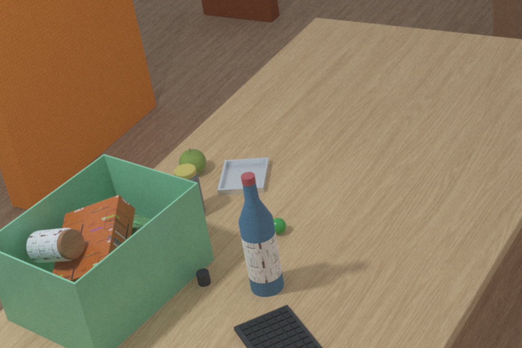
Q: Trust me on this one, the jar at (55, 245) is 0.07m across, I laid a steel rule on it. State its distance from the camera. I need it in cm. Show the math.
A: True size = 7.0 cm, as given
Edges: (54, 229), (56, 261)
Size in the image = sqrt((56 - 54)**2 + (261 - 229)**2) = 32 px
Focal length ~ 1040 px
Depth = focal length * true size / size in the image = 1040 * 7.0 / 32 = 227.5 cm
